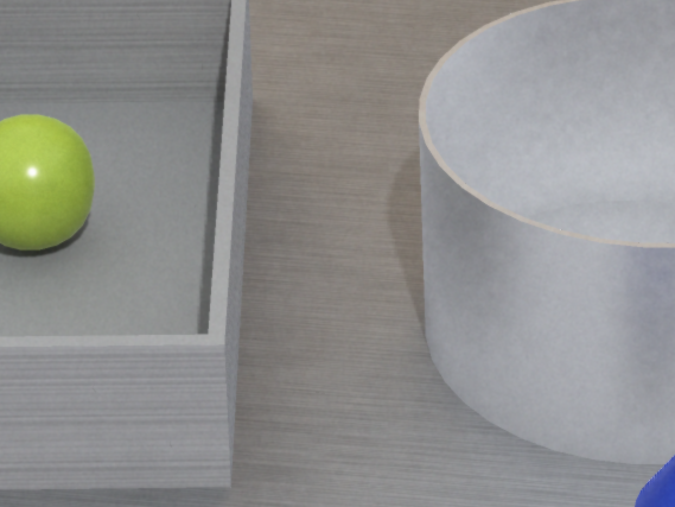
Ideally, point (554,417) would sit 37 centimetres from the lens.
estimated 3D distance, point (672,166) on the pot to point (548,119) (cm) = 7
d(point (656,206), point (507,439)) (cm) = 19
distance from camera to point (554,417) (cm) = 127
